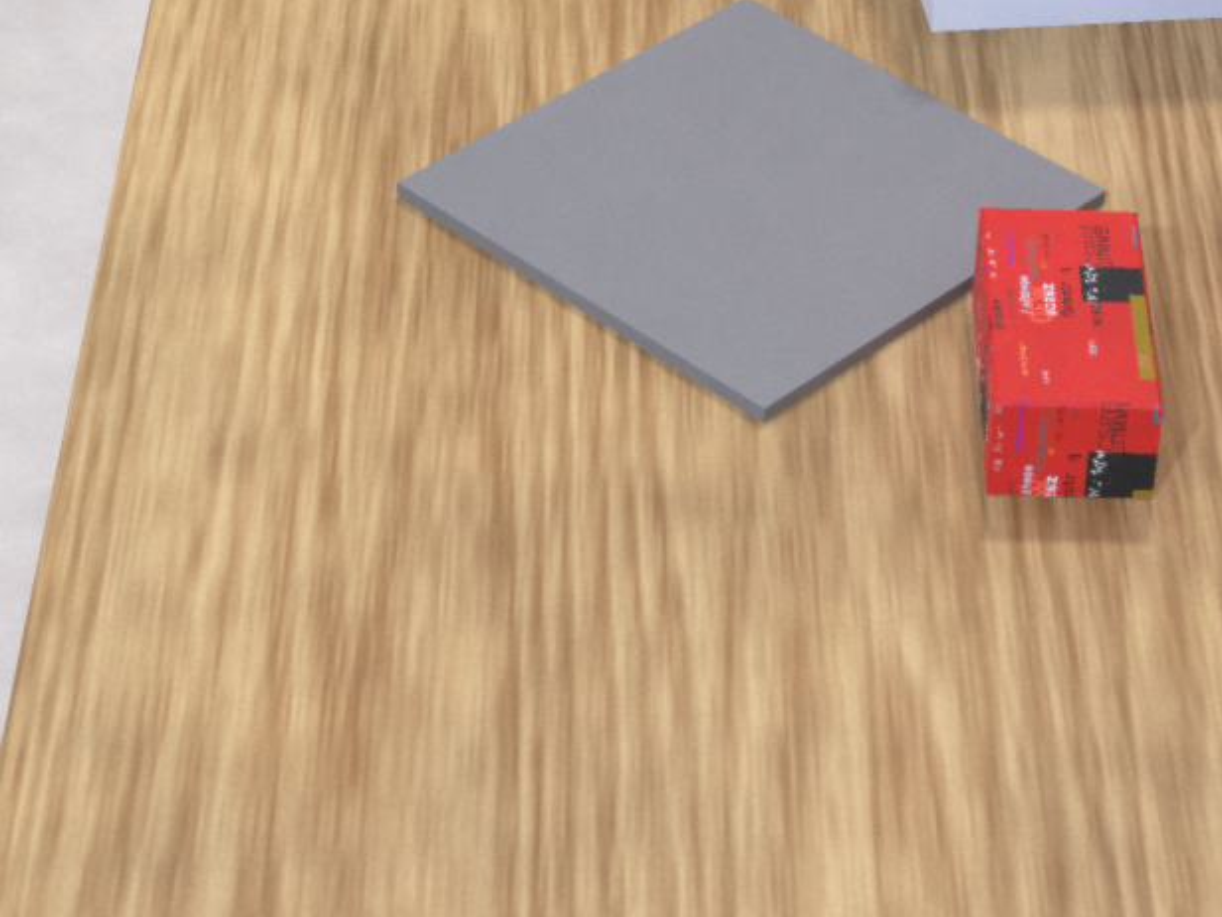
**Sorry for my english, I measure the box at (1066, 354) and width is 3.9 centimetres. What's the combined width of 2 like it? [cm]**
7.8 centimetres

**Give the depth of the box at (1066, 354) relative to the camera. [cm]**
79.9 centimetres

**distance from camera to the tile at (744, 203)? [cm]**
87.7 centimetres

